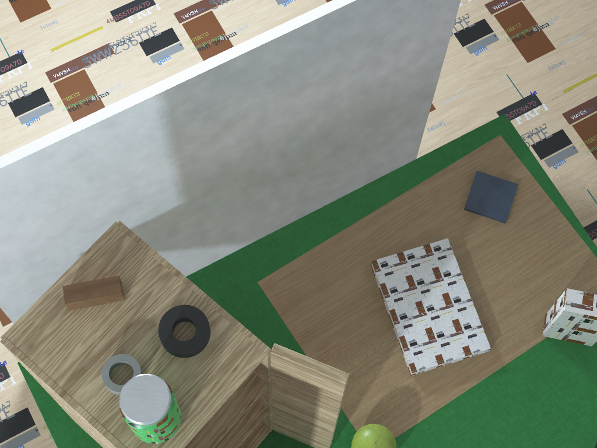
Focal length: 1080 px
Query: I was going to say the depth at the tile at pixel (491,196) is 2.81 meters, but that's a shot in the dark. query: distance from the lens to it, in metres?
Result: 2.14 meters.
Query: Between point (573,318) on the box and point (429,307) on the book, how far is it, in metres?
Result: I get 0.27 meters.
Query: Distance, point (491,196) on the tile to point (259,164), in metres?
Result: It comes to 0.53 meters.
